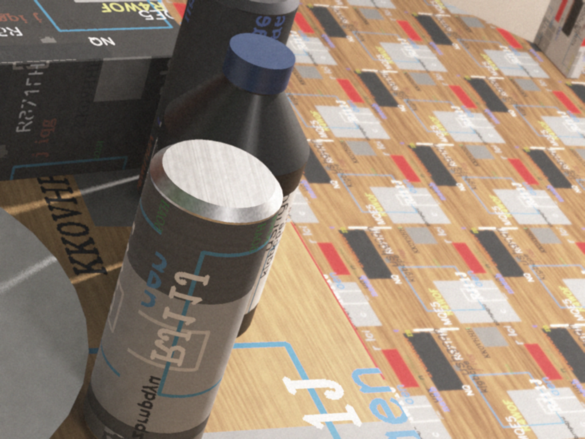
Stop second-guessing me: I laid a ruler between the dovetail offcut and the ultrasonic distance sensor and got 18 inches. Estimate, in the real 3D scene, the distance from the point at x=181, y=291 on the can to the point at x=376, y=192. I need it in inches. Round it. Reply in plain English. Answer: roughly 79 inches
